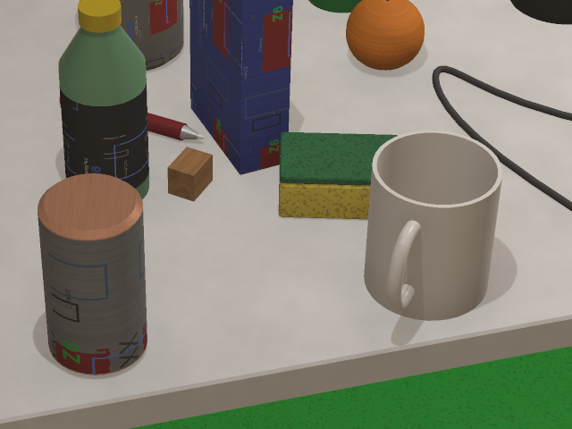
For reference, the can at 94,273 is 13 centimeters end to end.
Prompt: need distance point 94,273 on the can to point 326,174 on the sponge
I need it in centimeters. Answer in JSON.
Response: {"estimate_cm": 23.3}

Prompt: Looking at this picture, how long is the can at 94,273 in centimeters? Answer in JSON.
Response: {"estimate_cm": 13}

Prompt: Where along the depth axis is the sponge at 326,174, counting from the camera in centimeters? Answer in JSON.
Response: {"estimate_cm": 118}

